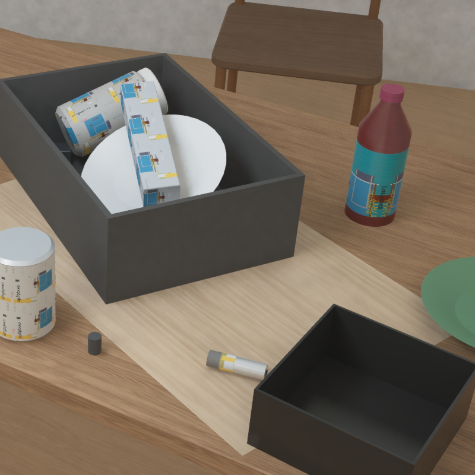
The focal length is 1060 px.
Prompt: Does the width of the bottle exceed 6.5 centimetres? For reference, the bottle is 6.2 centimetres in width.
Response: No.

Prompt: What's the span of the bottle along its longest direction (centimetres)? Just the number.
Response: 17.7

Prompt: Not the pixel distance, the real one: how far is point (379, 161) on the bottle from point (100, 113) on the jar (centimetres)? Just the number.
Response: 34.9

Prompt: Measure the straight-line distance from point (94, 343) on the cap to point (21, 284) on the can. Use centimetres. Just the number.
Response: 9.6

